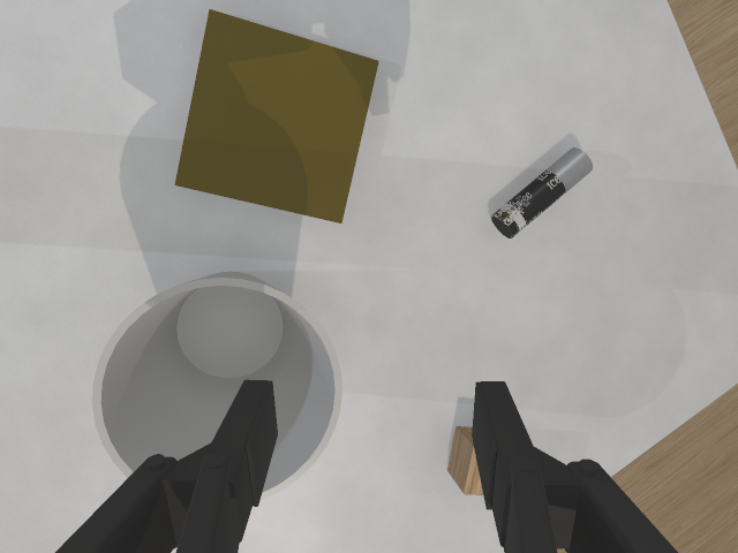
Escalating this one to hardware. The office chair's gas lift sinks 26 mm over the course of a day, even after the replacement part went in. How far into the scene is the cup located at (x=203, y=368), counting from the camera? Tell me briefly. Approximately 318 mm.
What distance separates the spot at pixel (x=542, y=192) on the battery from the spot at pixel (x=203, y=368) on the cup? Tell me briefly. The distance is about 220 mm.
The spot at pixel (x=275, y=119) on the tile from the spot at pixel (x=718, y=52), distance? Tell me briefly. 1371 mm or so.
